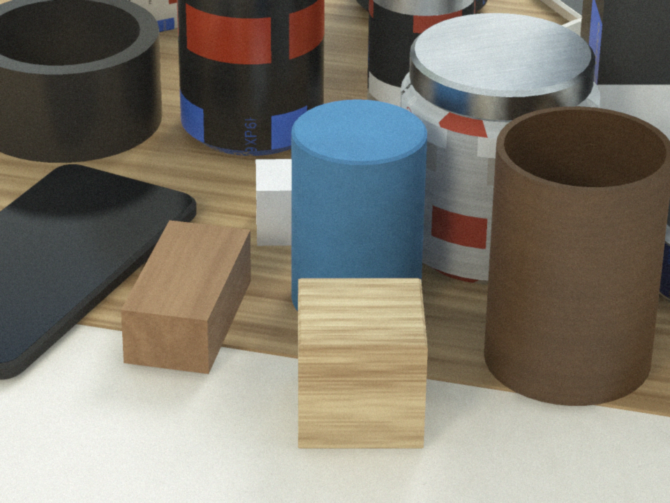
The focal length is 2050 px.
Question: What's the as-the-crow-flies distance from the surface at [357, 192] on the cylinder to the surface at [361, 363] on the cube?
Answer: 85 mm

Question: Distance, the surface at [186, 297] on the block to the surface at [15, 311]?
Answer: 78 mm

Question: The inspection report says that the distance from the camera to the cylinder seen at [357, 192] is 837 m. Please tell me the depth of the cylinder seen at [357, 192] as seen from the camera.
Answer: About 837 mm, going by the photo. Is 837 m a typo?

